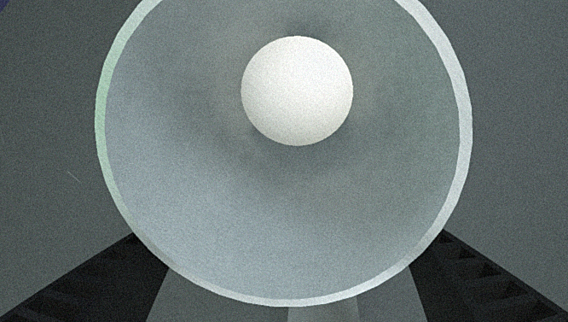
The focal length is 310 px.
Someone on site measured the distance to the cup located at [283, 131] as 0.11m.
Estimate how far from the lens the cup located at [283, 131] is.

0.11m

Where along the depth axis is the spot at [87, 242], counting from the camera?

roughly 0.15m

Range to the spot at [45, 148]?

roughly 0.13m

